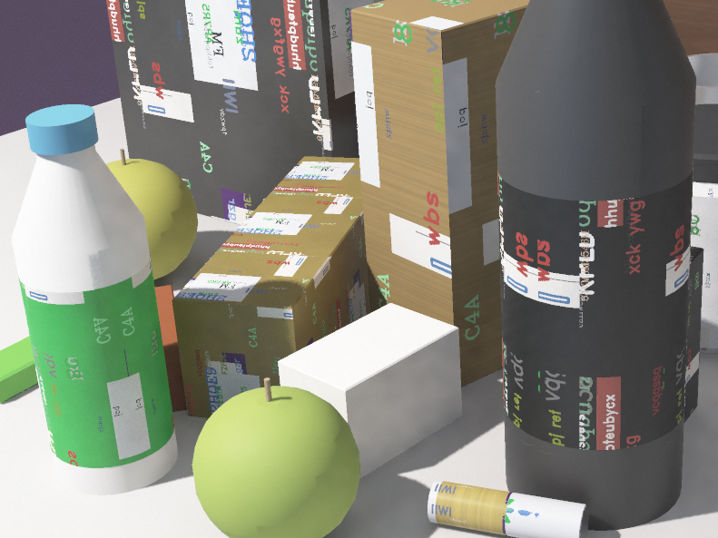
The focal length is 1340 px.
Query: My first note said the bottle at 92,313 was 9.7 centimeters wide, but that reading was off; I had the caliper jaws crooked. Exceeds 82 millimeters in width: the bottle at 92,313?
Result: no
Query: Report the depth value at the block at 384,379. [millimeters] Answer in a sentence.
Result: The block at 384,379 has a depth from the camera of 611 millimeters.
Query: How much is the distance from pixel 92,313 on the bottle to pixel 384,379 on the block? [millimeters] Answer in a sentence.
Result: A string stretched from pixel 92,313 on the bottle to pixel 384,379 on the block would measure 136 millimeters.
